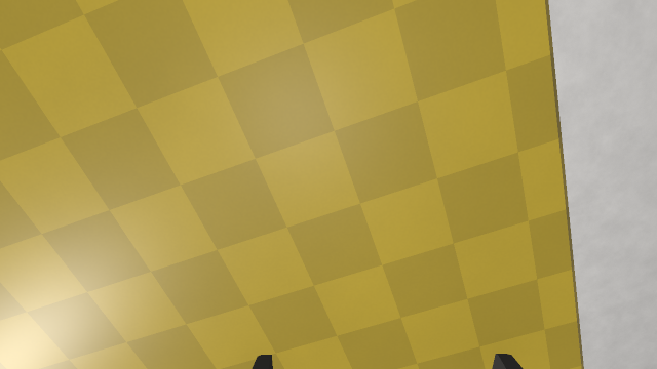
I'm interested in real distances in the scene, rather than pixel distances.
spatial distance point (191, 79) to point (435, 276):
9.3 cm
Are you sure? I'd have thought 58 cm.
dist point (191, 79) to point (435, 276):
9.3 cm
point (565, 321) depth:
12.3 cm
